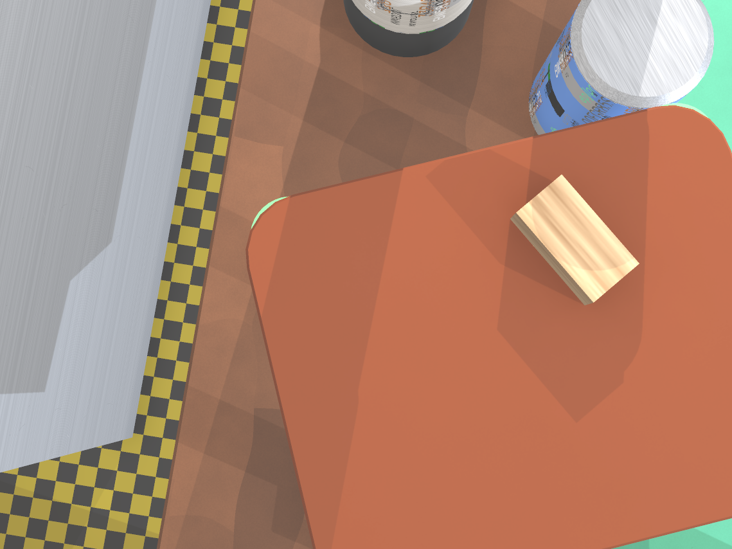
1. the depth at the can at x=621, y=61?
Estimated at 17.9 in.
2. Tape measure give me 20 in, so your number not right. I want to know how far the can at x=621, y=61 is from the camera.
According to the information above, 20 in.
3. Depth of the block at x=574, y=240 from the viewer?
The depth is 15.2 in.
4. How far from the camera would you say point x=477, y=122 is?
25.4 in.
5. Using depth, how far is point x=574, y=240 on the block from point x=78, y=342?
Straight line: 33.8 in.
